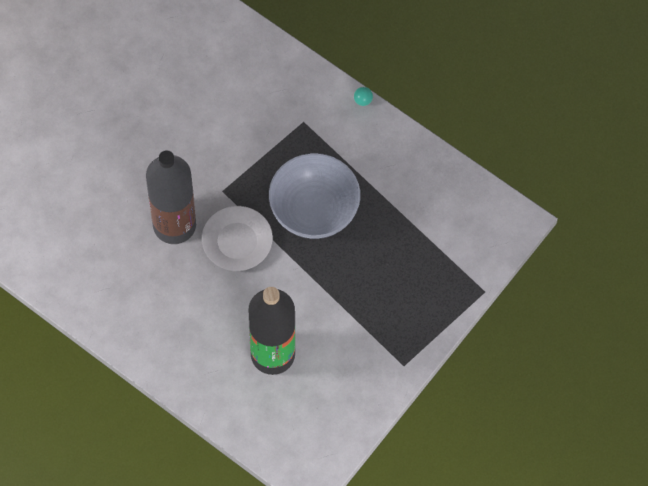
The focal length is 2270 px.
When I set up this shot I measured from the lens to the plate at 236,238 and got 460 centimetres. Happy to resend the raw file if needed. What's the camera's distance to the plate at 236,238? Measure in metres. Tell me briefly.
The depth of the plate at 236,238 is 4.6 meters.
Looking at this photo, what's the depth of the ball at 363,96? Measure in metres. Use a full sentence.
Measured from the camera, the ball at 363,96 is 4.7 meters away.
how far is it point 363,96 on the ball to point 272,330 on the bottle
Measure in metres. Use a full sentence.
A straight line from point 363,96 on the ball to point 272,330 on the bottle would be 0.65 meters long.
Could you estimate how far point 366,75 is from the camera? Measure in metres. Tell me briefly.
The distance from the camera to point 366,75 is 5.83 meters.
